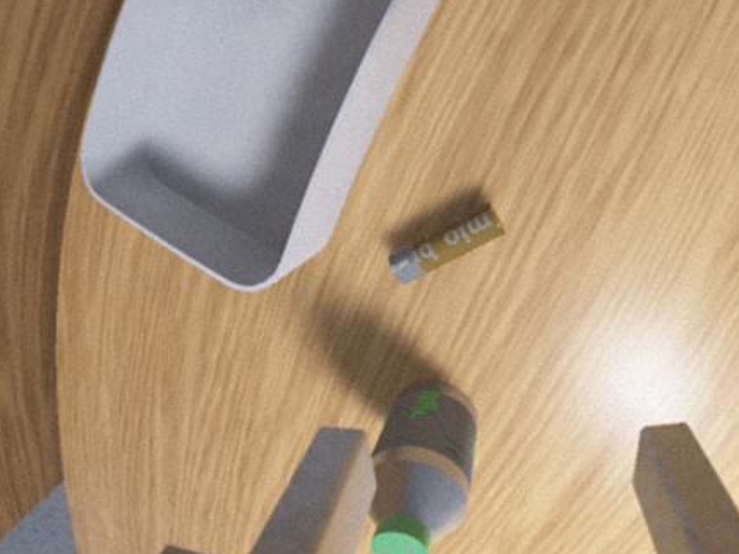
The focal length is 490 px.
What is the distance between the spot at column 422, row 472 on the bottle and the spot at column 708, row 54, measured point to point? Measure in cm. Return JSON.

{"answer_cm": 29.6}

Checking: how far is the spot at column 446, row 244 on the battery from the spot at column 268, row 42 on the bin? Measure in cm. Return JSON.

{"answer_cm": 17.7}

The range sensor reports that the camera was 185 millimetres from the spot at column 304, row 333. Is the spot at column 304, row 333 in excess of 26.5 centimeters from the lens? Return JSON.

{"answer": false}

